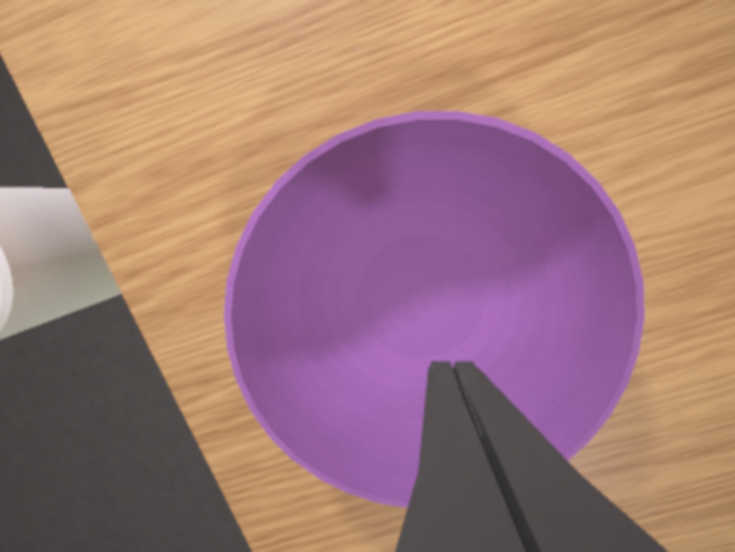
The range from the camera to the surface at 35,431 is 1186 mm.
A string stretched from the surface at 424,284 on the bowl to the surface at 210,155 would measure 133 mm.
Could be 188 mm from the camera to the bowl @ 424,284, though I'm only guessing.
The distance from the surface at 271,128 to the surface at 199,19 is 60 mm.
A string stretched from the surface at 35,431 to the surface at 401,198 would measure 1517 mm.
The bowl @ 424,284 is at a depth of 206 mm.
